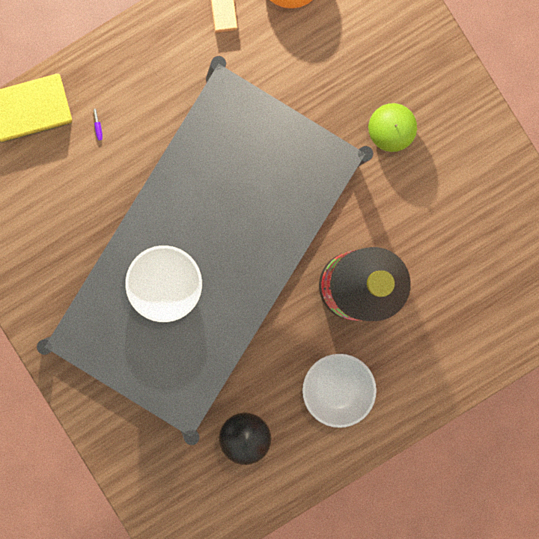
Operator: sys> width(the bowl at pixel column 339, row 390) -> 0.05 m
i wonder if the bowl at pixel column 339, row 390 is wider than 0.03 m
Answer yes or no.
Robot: yes
